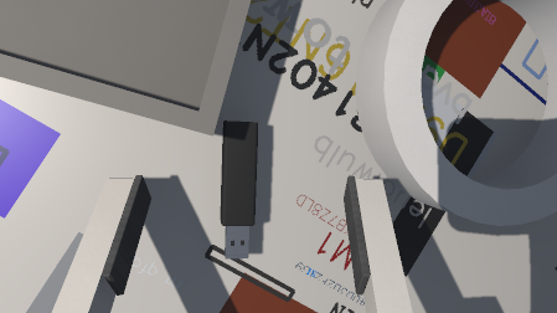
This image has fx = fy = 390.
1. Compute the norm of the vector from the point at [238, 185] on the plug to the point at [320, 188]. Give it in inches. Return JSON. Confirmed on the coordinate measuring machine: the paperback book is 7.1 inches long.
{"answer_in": 1.4}
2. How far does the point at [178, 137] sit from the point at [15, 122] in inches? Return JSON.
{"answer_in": 2}
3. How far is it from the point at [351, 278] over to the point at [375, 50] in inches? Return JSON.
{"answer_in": 3.5}
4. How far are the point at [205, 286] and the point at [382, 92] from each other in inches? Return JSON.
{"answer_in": 3.7}
